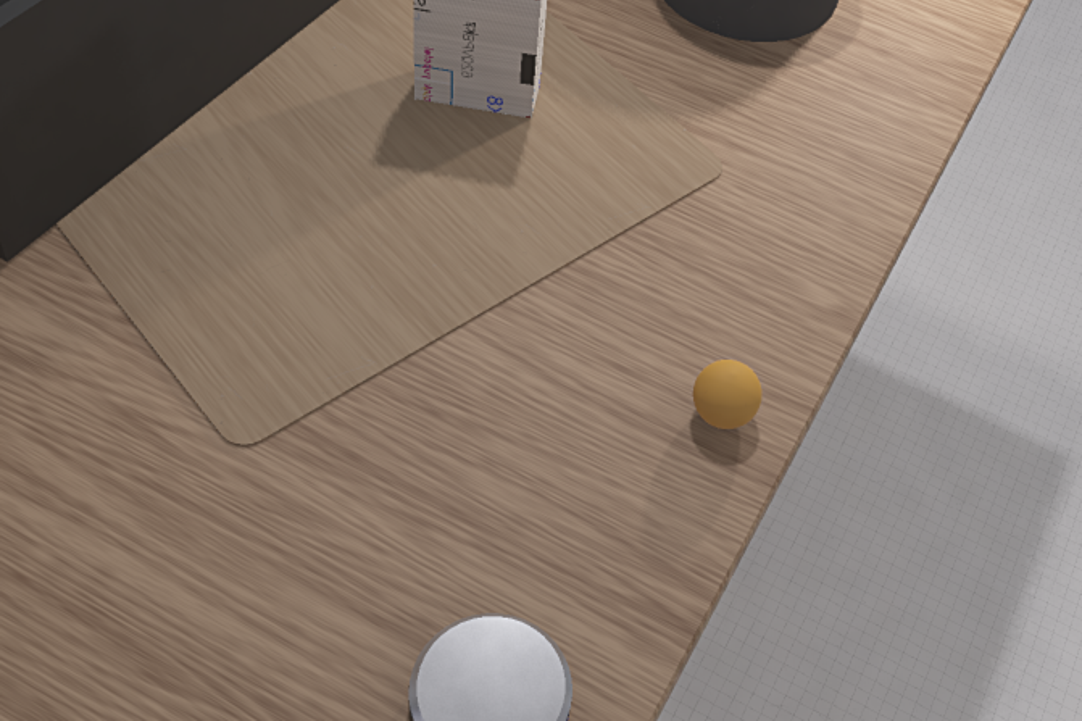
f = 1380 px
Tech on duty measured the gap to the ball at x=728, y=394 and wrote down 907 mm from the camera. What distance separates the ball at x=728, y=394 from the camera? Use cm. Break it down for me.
Depth = 90.7 cm (given)
So the depth is 90.7 cm.
